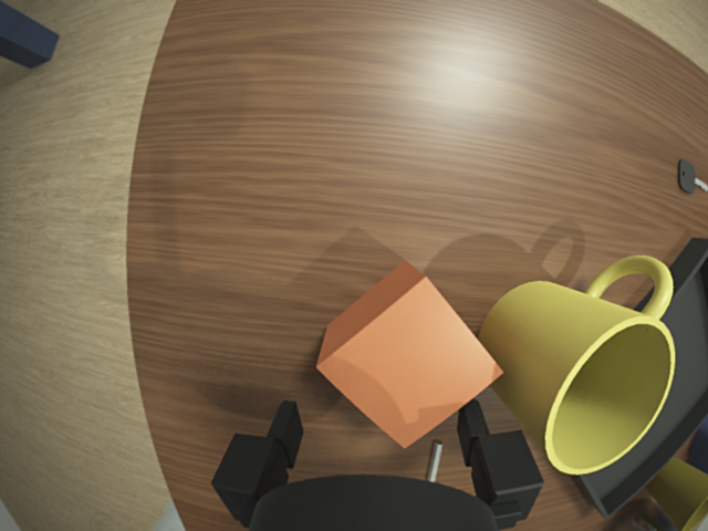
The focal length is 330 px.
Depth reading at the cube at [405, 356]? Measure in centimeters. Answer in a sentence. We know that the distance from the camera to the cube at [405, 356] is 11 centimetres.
You said it's 11 centimetres.
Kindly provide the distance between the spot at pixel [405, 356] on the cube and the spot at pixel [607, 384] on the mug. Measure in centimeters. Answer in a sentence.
I get 11.4 centimetres.
